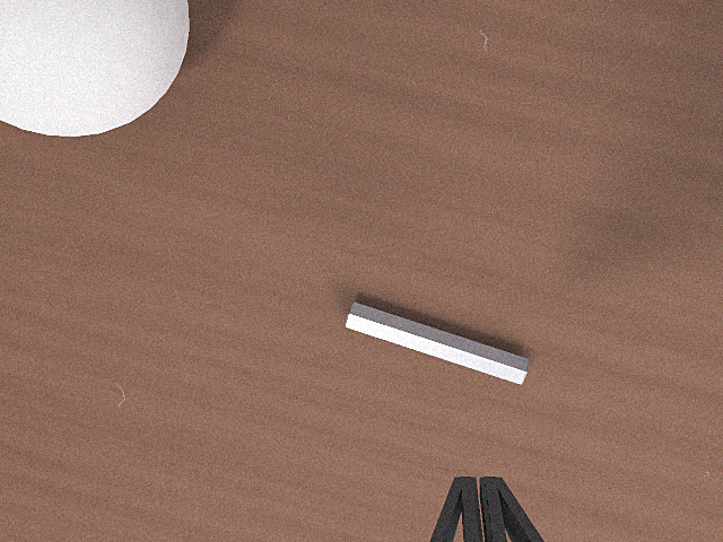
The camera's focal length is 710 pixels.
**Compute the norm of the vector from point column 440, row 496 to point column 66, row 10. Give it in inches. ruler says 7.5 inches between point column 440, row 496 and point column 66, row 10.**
I get 7.5 inches.

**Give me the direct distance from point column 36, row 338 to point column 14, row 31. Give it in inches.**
I get 5.4 inches.

